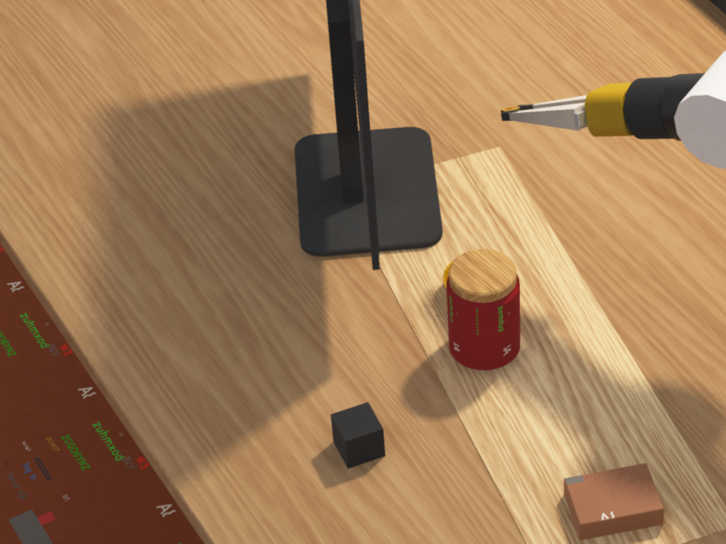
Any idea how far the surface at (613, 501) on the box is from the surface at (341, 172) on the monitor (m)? 0.58 metres
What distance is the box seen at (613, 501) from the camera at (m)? 2.26 metres
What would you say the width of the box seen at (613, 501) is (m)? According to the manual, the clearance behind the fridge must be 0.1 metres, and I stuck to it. 0.1 metres
